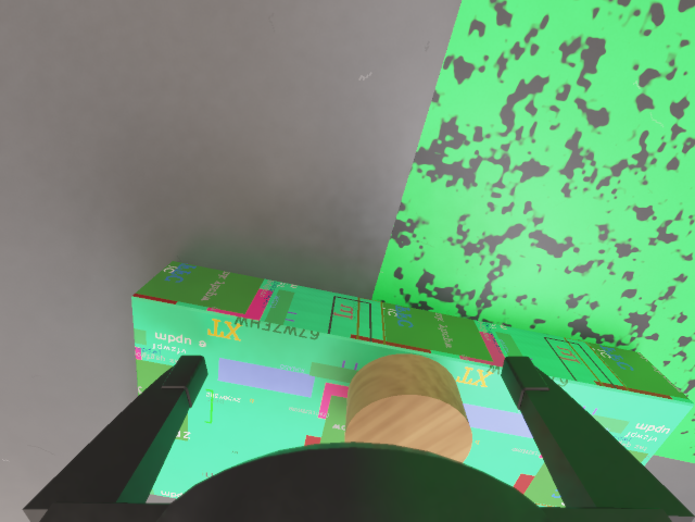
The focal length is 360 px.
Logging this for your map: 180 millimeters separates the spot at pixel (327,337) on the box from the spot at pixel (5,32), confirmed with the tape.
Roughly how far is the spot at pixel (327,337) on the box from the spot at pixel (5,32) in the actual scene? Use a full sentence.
From the spot at pixel (327,337) on the box to the spot at pixel (5,32) it is 180 millimeters.
